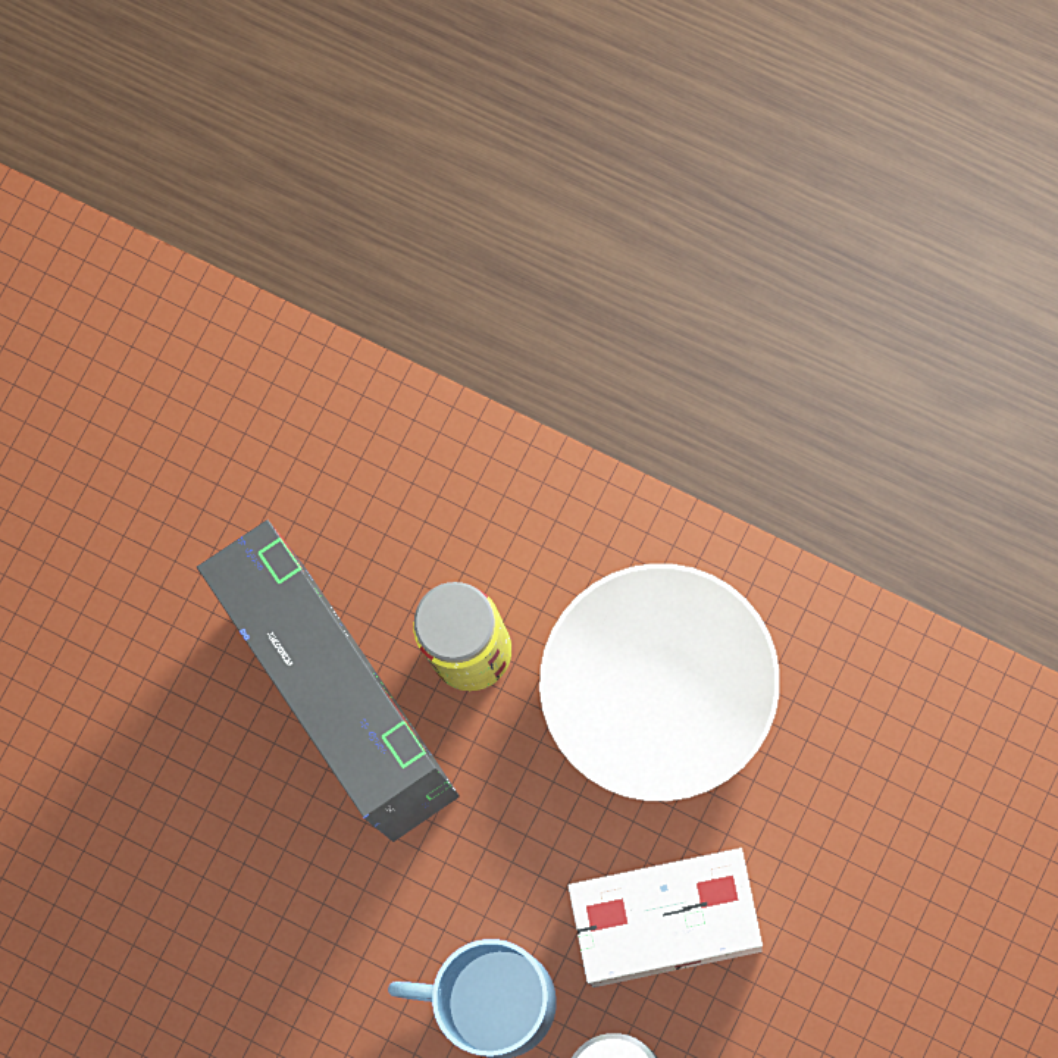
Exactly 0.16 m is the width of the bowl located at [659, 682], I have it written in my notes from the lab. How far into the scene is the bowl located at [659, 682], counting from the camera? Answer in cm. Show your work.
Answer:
True size = 16.0 cm (from the question)
Edge pixels: (541, 682), (778, 682)
Size in the image = 778 - 541 = 237 px
Focal length ~ 2780 px
Depth = focal length * true size / size in the image = 2780 * 16.0 / 237 = 187.7 cm
